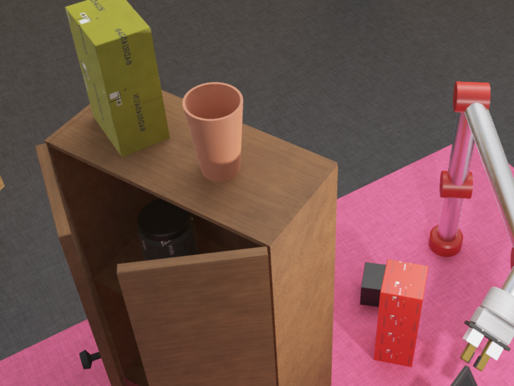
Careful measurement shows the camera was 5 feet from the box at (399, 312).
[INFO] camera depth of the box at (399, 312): 5 feet
